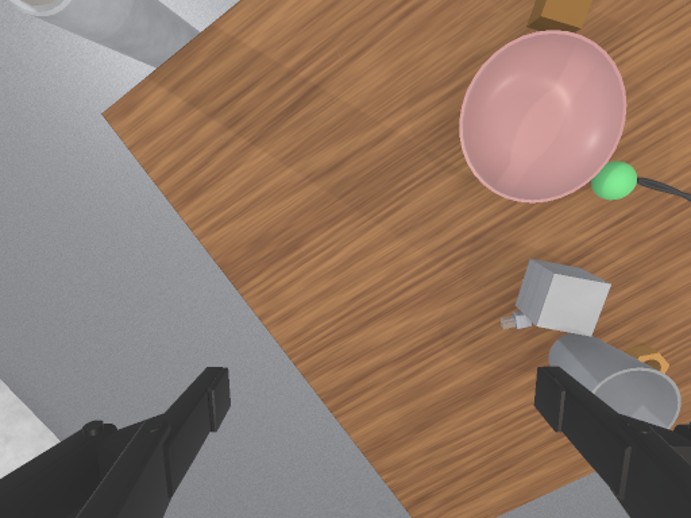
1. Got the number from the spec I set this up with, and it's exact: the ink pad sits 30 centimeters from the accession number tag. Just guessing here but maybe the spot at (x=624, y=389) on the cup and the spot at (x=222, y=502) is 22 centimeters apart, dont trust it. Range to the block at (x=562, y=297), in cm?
40.6
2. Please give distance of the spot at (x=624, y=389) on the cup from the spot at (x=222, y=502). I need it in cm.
165.4
